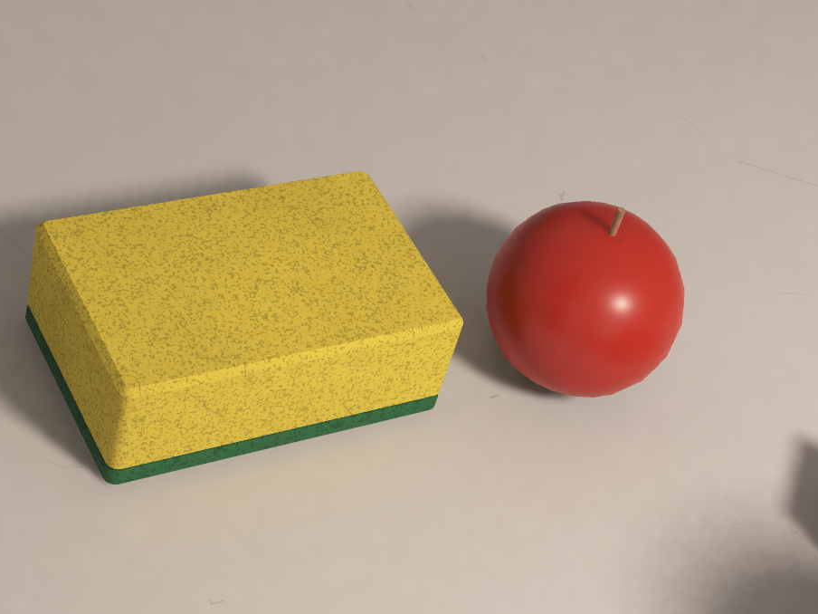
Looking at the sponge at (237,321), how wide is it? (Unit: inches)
3.2 inches.
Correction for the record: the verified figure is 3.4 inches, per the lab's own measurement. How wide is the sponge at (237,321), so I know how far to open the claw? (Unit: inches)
3.4 inches.
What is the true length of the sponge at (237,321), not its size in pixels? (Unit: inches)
5 inches.
